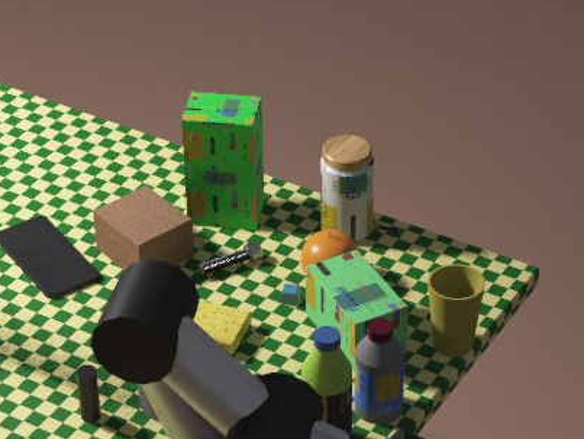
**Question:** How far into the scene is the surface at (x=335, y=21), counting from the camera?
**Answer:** 483 cm

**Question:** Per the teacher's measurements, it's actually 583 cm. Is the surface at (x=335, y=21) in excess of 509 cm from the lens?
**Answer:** yes

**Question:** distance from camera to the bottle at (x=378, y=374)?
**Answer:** 278 cm

